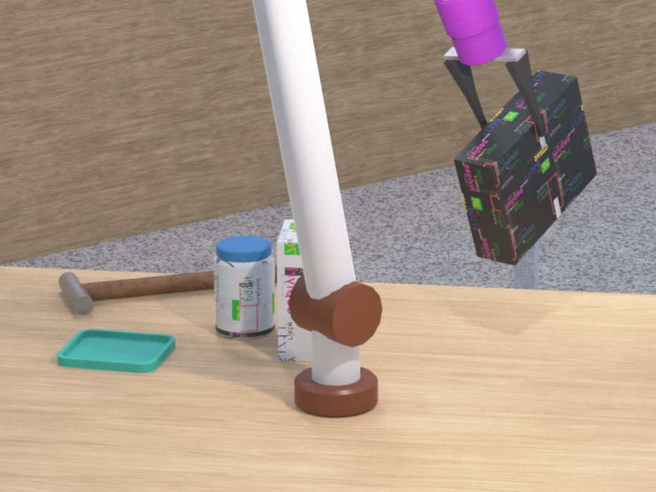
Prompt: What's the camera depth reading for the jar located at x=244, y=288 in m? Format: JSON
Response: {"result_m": 3.72}

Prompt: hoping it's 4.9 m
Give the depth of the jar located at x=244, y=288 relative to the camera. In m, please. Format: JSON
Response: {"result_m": 3.72}

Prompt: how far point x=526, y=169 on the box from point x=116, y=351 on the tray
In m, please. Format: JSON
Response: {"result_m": 0.58}

